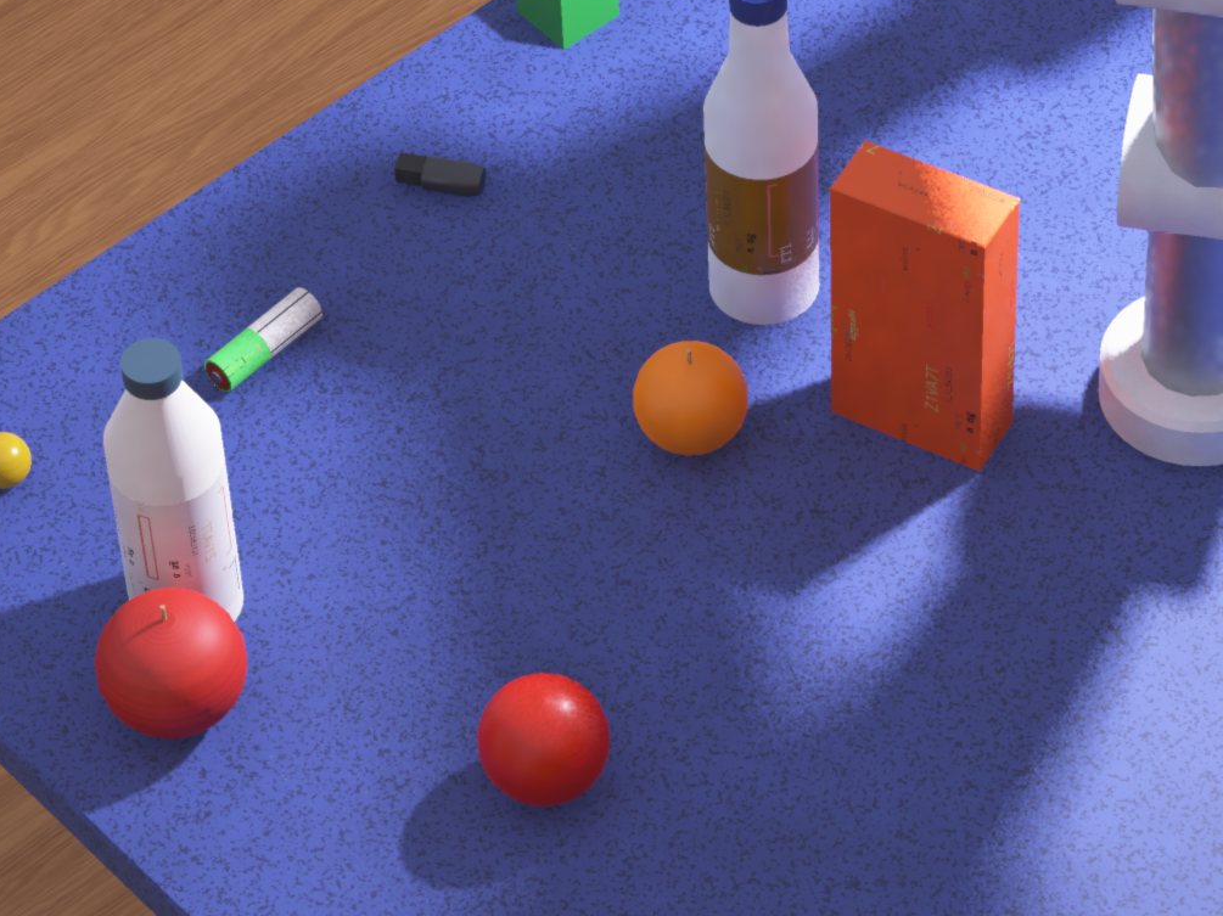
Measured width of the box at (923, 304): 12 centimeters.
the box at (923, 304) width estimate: 12 centimeters
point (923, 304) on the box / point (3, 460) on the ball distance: 61 centimeters
